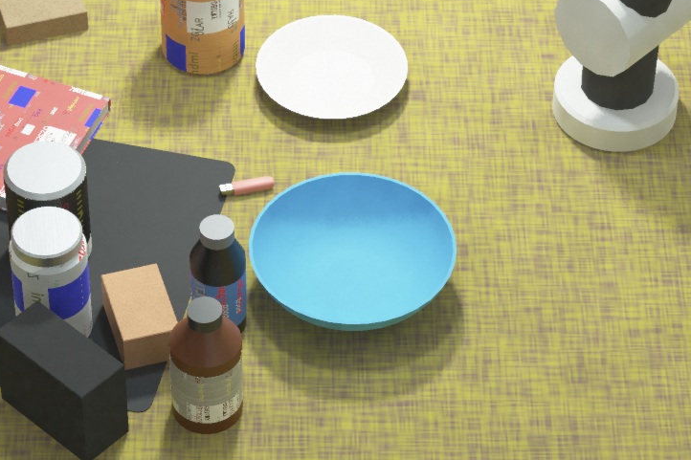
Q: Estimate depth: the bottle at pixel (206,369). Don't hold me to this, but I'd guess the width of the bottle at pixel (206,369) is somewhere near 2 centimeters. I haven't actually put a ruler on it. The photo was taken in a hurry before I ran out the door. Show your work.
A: Real size ≈ 6.0 cm
Edges: (170, 366), (241, 364)
Apparent size = sqrt((241 - 170)^2 + (366 - 364)^2) = 71 px
Focal length ≈ 2750 px
Distance from the camera = focal length * real size / apparent size = 2750 * 6.0 / 71 = 232.4 cm
